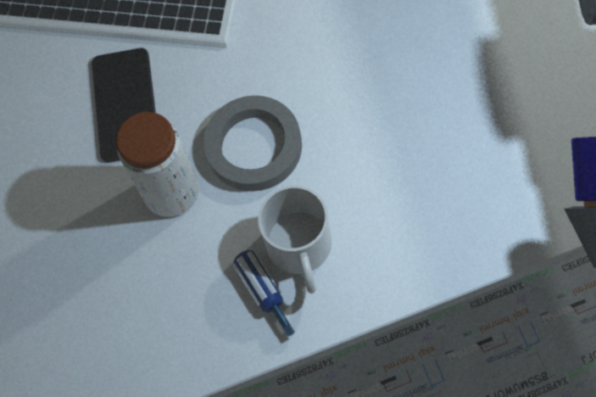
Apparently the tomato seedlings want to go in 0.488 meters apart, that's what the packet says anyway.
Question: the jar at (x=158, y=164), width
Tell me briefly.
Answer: The jar at (x=158, y=164) has a width of 0.061 meters.

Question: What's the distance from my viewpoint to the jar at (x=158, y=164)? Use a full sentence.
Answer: The range from the camera to the jar at (x=158, y=164) is 1.122 meters.

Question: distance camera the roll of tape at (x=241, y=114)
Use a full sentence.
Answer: The range from the camera to the roll of tape at (x=241, y=114) is 1.285 meters.

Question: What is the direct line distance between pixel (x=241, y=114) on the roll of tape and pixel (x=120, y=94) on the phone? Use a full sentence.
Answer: The direct distance between pixel (x=241, y=114) on the roll of tape and pixel (x=120, y=94) on the phone works out to 0.15 meters.

